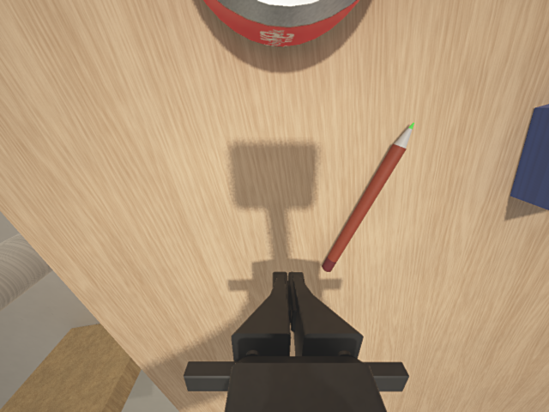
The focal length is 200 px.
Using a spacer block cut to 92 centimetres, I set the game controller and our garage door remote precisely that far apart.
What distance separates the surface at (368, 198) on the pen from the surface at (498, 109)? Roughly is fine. 8 centimetres
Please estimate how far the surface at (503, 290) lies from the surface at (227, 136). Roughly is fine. 26 centimetres
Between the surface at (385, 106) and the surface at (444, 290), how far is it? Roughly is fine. 17 centimetres
